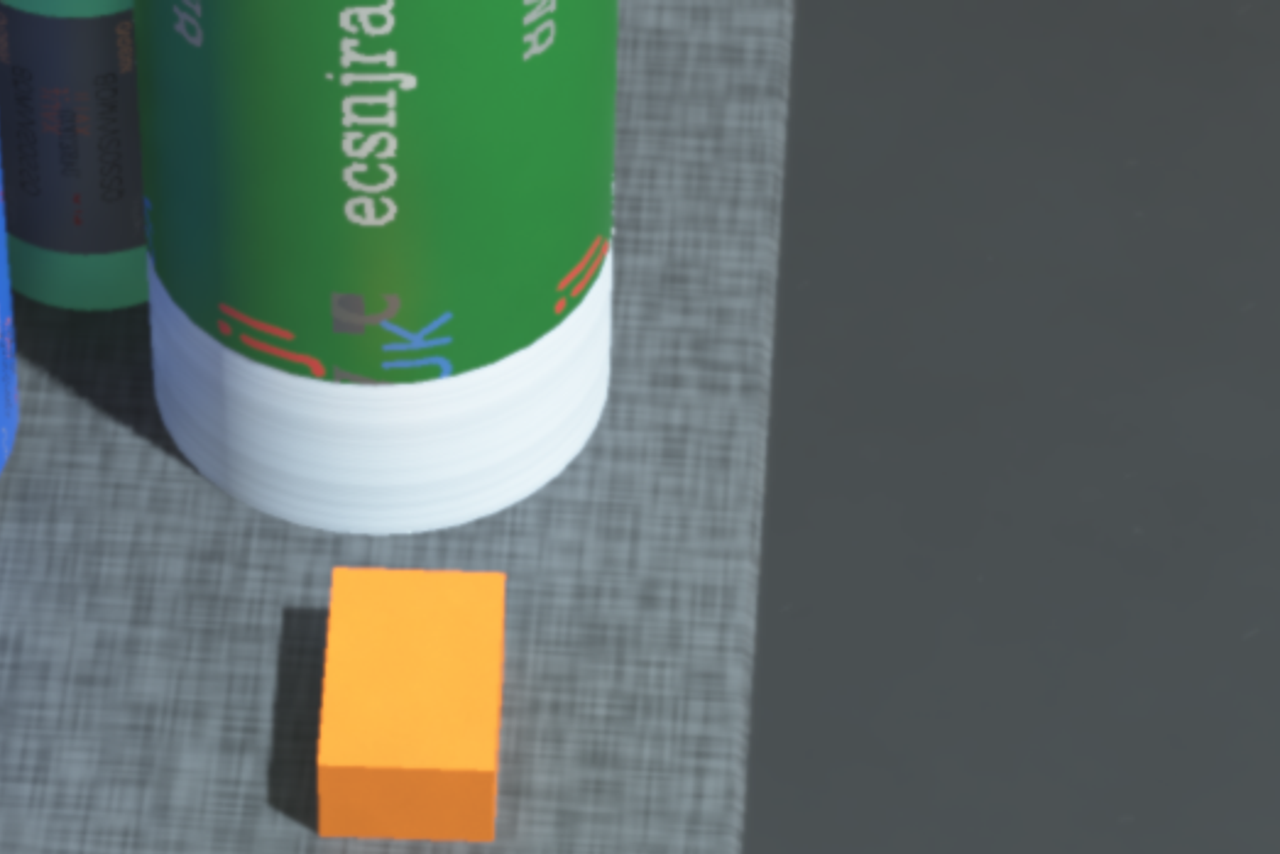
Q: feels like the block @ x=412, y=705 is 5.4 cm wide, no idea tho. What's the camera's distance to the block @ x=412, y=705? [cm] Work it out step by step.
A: Physical size ≈ 3.2 cm
Endpoints: (323, 700), (500, 708)
Apparent size = √((500 - 323)² + (708 - 700)²) = 177 px
Focal length ≈ 6330 px
Distance = focal length × physical size / apparent size = 6330 × 3.2 / 177 = 114.4 cm
